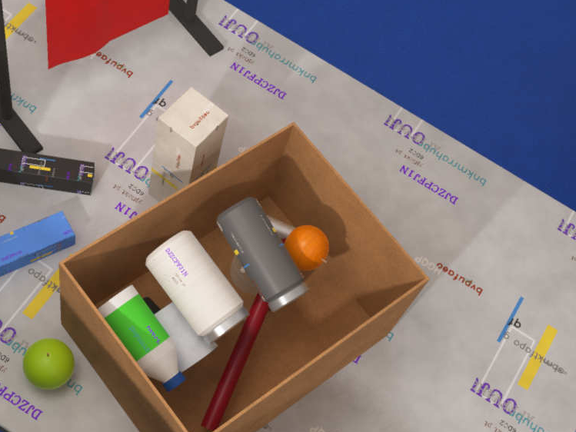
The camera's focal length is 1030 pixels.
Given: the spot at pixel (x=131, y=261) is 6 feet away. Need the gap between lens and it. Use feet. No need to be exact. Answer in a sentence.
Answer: It's 6 feet, as stated.
